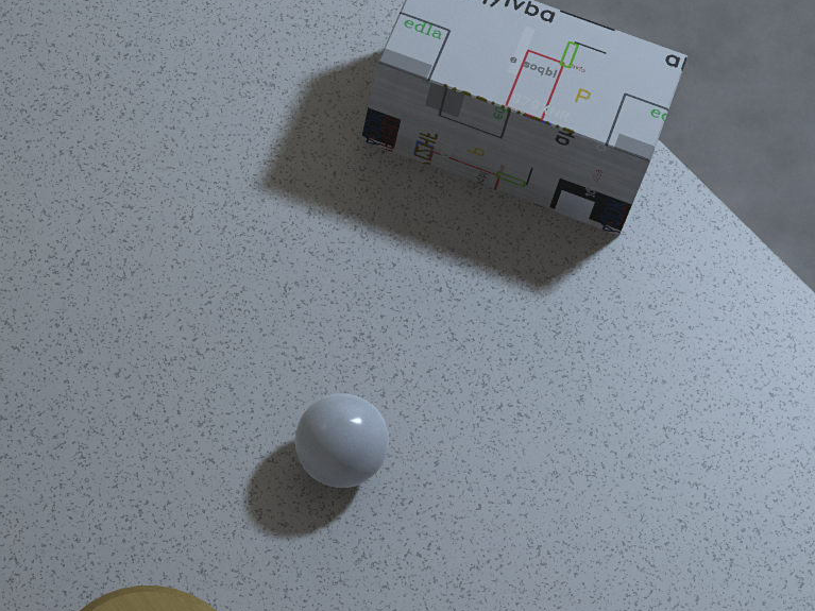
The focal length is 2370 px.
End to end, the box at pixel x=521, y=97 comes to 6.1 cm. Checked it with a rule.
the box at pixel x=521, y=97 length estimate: 6.1 cm.
